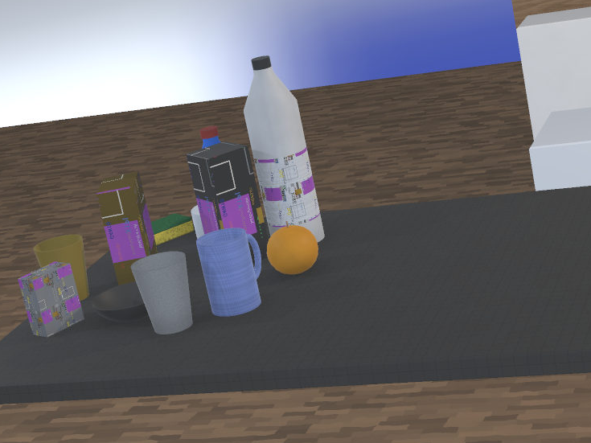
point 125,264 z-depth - 2.43 m
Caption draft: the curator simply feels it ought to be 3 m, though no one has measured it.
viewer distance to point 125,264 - 2.43 m
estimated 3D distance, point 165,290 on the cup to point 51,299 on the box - 0.22 m
